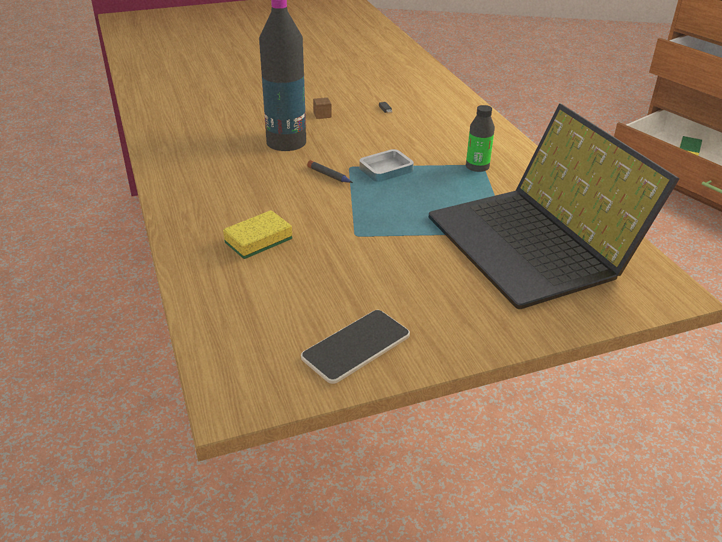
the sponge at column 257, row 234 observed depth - 1274 millimeters
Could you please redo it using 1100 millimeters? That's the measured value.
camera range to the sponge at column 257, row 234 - 1100 millimeters
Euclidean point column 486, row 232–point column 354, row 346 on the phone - 329 millimeters
